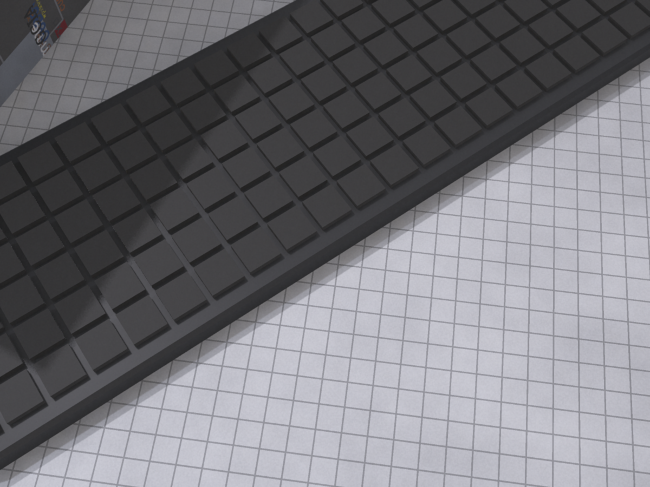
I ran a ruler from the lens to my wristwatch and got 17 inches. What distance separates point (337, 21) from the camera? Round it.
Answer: 16 inches
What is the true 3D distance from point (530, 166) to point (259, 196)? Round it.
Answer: 5 inches
